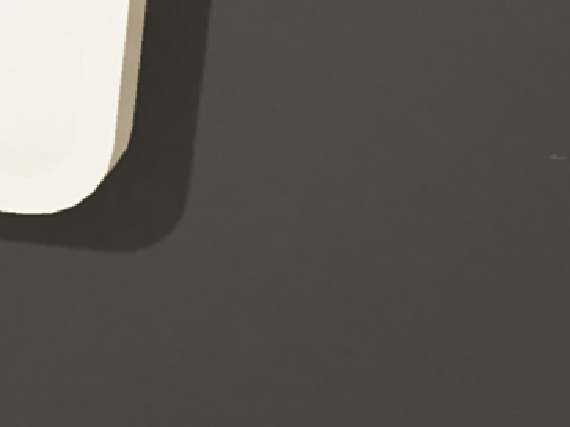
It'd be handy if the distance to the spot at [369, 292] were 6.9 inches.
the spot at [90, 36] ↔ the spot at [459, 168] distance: 3.8 inches.
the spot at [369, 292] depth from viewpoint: 9.6 inches.
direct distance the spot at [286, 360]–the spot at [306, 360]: 0.2 inches.
